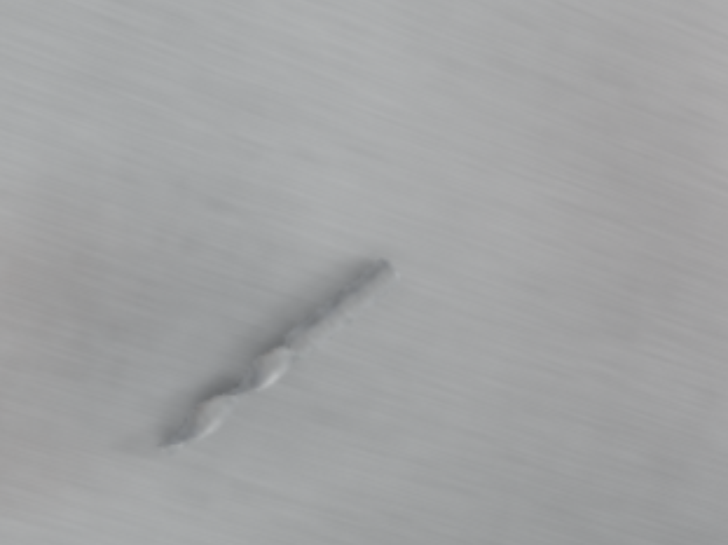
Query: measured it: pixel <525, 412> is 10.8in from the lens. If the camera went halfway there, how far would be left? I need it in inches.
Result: 5.4in.
